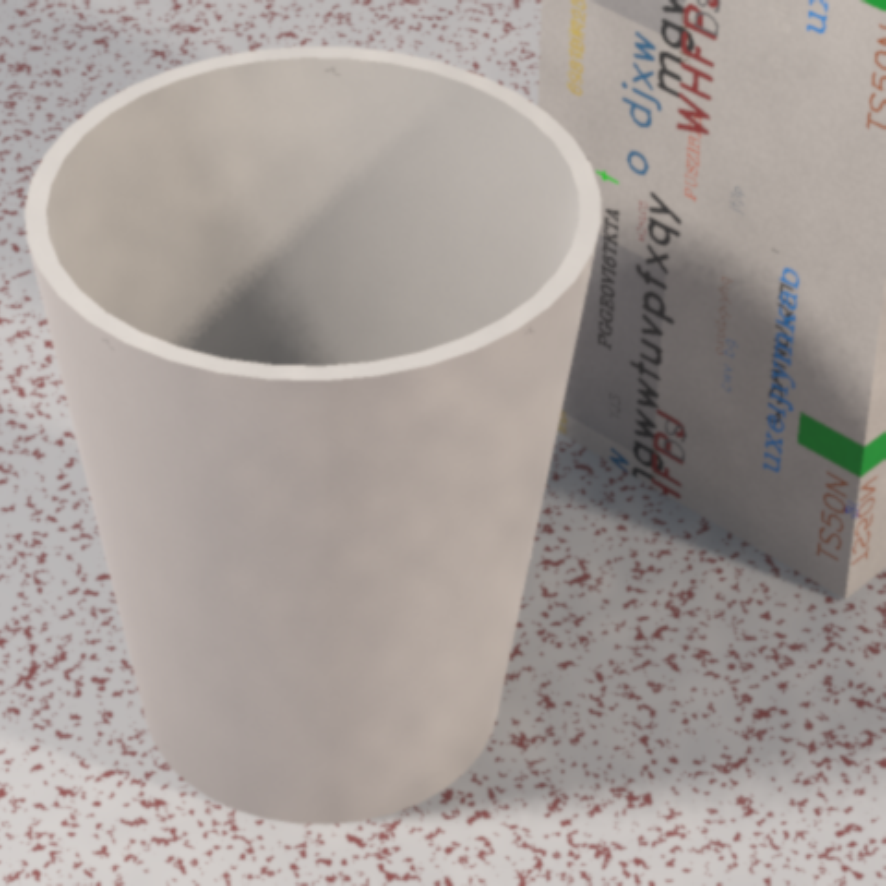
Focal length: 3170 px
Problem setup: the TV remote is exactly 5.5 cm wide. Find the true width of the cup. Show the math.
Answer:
Depth ≈ 45.1 cm
Opposite edges: (61, 378), (545, 480)
Apparent size = √((545 - 61)² + (480 - 378)²) = 495 px
Real size = depth · apparent size / focal length = 45.1 · 495 / 3170 = 7.0 cm
